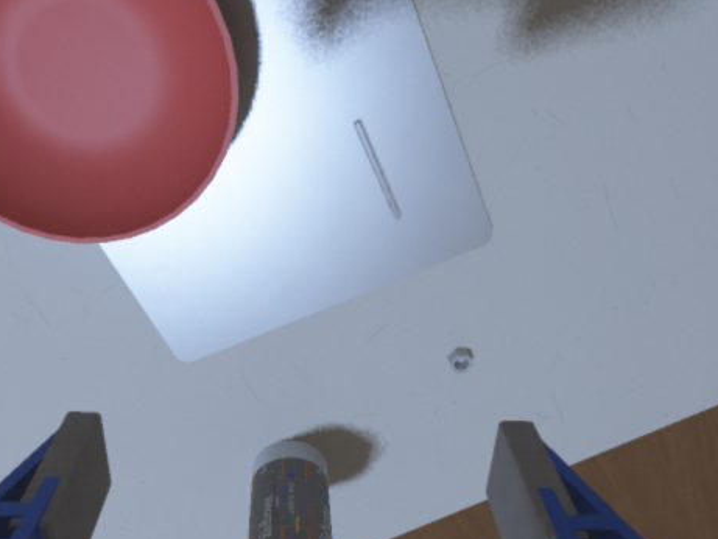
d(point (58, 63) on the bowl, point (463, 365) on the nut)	11.1 inches.
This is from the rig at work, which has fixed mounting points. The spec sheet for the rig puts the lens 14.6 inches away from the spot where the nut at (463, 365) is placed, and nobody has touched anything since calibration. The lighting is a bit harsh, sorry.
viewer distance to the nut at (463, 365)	14.6 inches.
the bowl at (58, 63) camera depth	10.4 inches.
